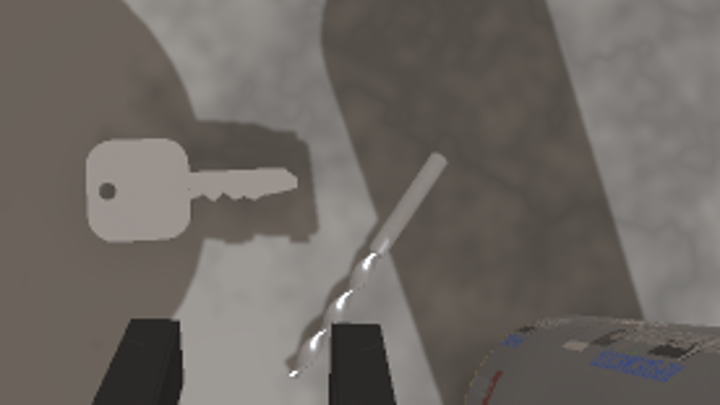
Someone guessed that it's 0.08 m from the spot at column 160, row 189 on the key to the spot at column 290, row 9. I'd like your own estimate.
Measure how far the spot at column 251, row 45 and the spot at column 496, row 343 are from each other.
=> ~0.092 m
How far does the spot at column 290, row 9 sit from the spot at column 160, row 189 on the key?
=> ~0.053 m
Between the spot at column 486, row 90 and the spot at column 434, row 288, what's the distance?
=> ~0.05 m
